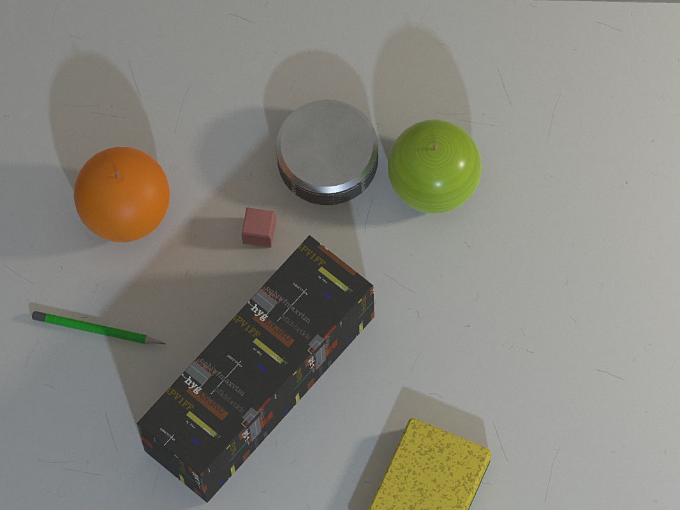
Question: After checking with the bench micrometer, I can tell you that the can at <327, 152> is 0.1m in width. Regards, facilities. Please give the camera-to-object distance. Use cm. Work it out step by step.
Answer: Real size = 10.0 cm (as stated)
Edge pixels: (276, 152), (377, 152)
Size in the image = 377 - 276 = 101 px
Focal length: about 2840 px
Distance = focal length * real size / size in the image = 2840 * 10.0 / 101 = 281.2 cm
